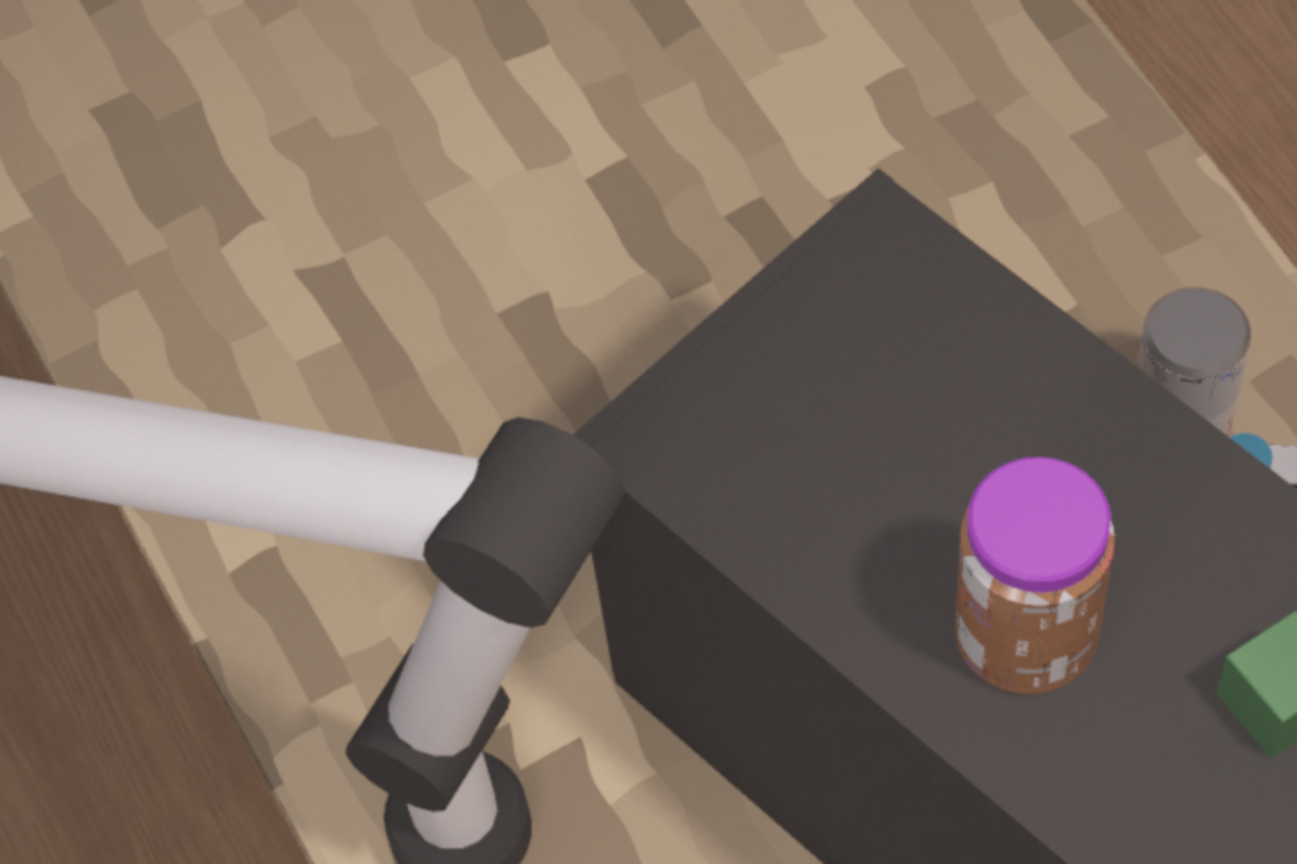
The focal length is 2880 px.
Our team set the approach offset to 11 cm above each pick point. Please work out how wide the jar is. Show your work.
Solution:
Depth ≈ 138.0 cm
Edge pixels: (960, 564), (1107, 585)
Size in the image = sqrt((1107 - 960)^2 + (585 - 564)^2) = 148 px
True size = depth * size in the image / focal length = 138.0 * 148 / 2880 = 7.1 cm
